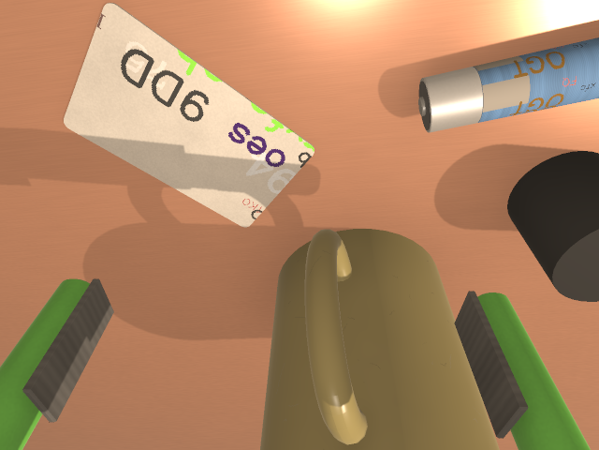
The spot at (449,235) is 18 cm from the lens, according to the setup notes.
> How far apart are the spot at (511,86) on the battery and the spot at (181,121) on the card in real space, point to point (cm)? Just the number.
11.8
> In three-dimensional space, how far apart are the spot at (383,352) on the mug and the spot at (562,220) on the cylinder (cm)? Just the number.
8
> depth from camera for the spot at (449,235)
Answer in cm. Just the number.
18
